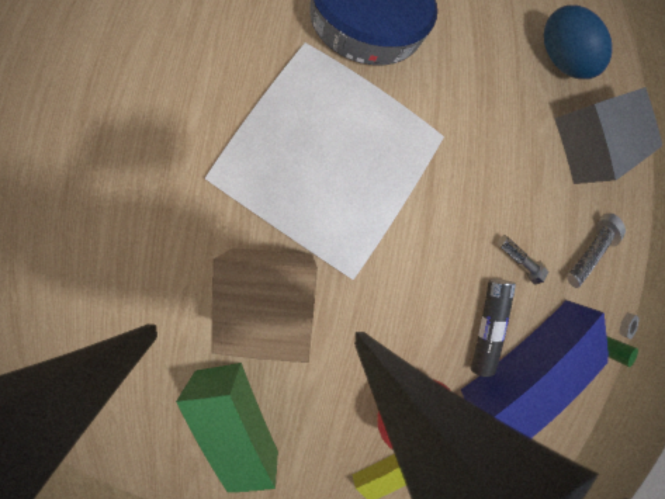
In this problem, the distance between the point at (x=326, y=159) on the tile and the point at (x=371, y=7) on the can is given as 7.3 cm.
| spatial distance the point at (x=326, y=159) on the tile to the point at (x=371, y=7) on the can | 7.3 cm |
